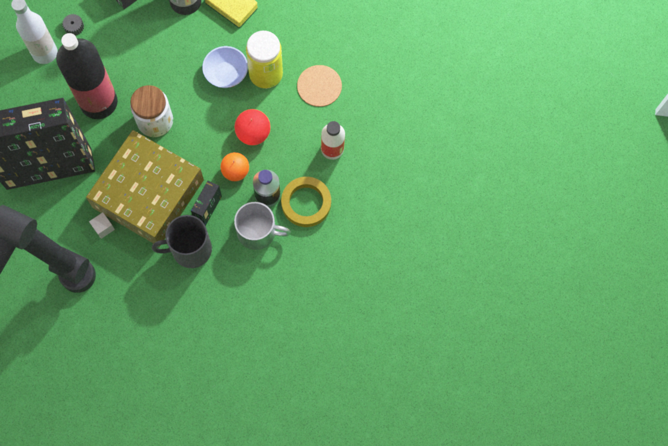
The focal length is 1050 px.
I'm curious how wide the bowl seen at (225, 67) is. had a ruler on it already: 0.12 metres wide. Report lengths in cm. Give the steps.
Physical span = 12.0 cm (as stated)
No estimate is needed, so the answer is 12.0 cm.
